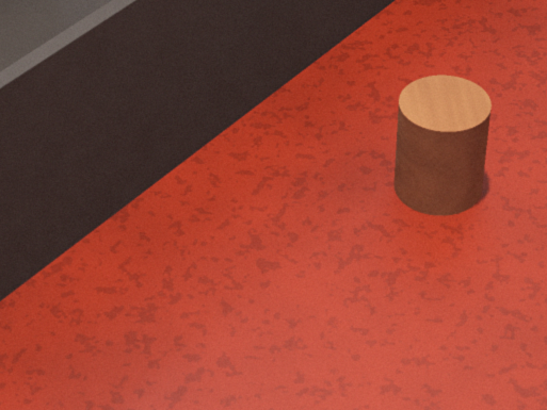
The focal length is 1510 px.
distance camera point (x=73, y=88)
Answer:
Its depth is about 45.2 cm.
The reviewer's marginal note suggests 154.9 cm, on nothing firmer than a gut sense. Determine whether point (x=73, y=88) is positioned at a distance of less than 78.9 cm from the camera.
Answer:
Yep
